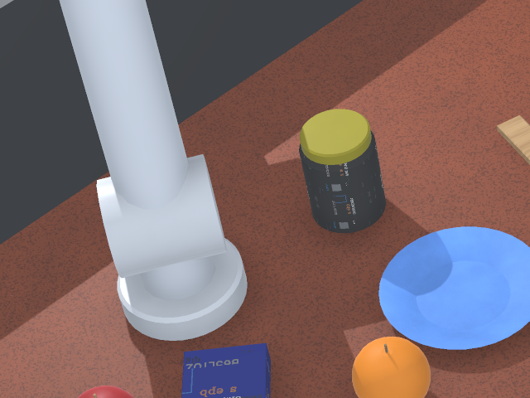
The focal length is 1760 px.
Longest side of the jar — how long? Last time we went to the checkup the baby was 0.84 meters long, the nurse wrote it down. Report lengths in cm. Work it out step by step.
Depth ≈ 186.0 cm
Edge pixels: (330, 110), (354, 231)
Size in pixels = sqrt((354 - 330)^2 + (231 - 110)^2) = 123 px
True size = depth * size in pixels / focal length = 186.0 * 123 / 1760 = 13.0 cm
